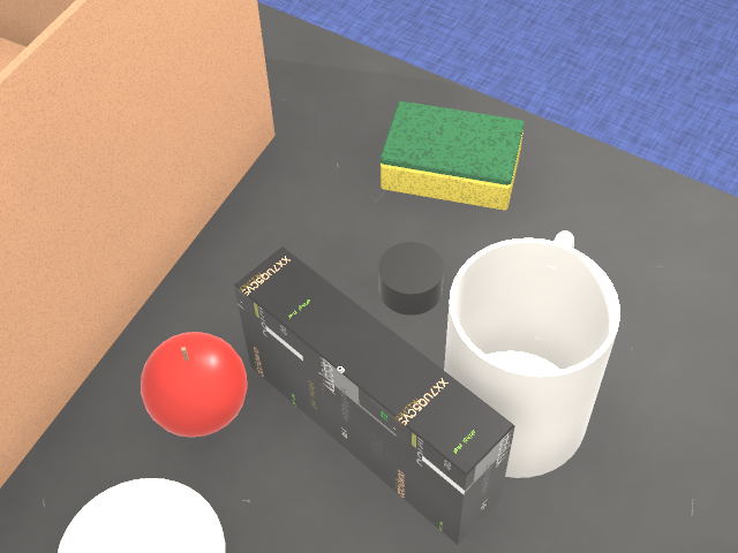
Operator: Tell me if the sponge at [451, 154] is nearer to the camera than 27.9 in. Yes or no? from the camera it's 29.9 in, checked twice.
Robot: No.
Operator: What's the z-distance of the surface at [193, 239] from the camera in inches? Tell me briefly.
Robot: The camera is 29.9 in from the surface at [193, 239].
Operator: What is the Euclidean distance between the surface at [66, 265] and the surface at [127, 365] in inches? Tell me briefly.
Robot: It comes to 4.1 in.
